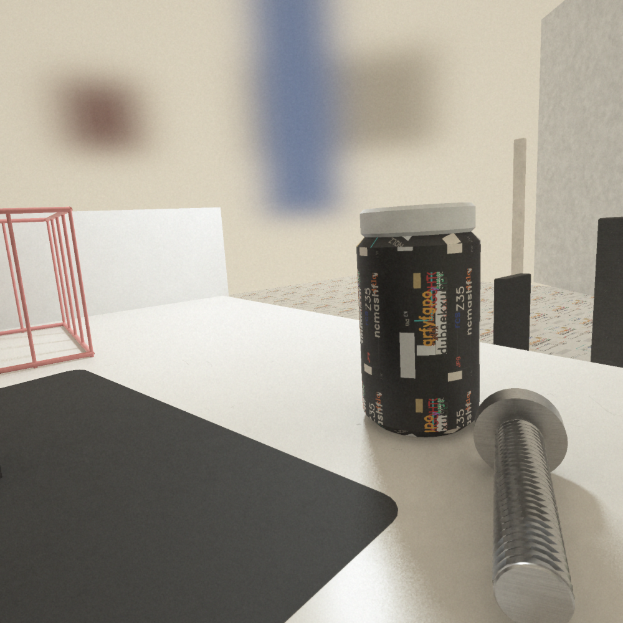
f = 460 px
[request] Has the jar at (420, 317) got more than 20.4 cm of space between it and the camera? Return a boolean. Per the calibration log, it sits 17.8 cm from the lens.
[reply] false
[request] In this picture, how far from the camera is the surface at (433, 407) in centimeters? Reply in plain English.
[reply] That's 18.4 cm.
